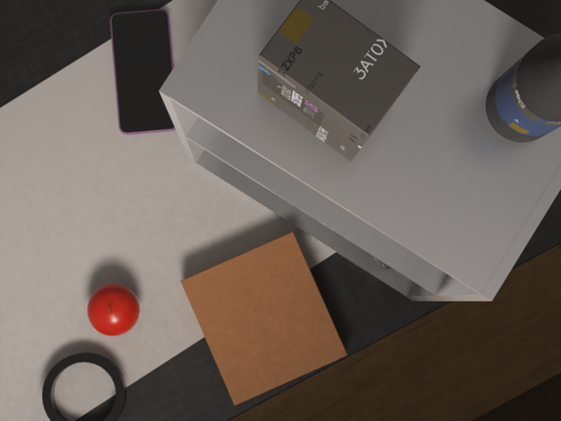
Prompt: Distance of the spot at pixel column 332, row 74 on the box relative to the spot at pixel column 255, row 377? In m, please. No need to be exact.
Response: 0.64 m

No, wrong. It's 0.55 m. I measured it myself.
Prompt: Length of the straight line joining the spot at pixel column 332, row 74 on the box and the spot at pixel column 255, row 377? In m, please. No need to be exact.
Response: 0.55 m

